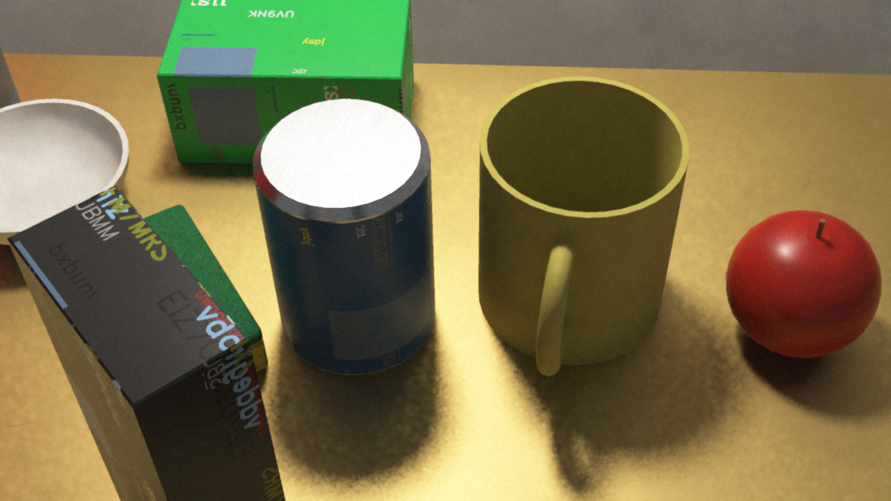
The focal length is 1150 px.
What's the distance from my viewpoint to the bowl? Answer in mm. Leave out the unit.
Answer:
630
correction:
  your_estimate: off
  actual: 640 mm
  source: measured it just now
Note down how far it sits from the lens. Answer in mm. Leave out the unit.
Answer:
640
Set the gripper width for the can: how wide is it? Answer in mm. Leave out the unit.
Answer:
72
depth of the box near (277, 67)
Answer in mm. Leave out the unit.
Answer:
600
